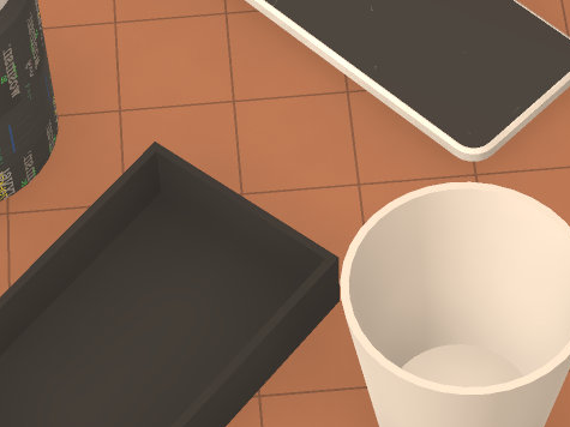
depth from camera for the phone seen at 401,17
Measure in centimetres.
about 103.2 cm

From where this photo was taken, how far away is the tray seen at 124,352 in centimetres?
about 94.9 cm

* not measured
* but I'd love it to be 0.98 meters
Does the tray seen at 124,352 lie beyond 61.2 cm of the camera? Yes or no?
yes

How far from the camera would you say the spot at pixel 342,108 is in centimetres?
about 101.7 cm

